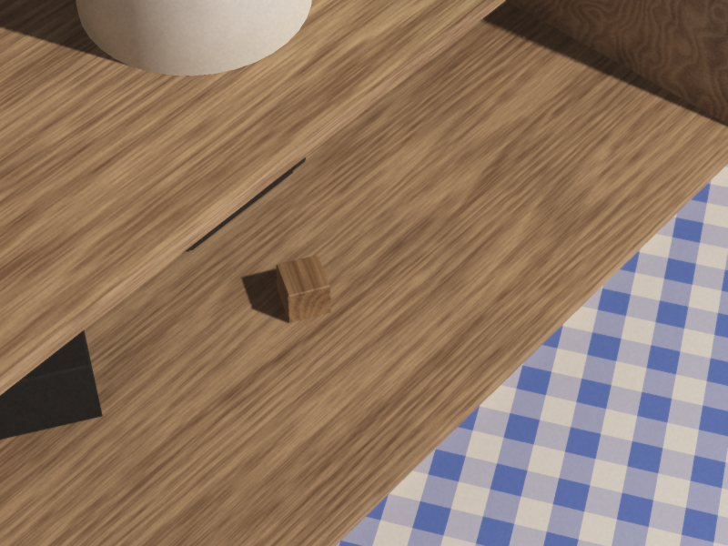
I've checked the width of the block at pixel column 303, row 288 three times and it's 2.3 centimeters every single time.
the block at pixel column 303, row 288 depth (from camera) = 68.1 centimeters
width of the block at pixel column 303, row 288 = 2.3 centimeters
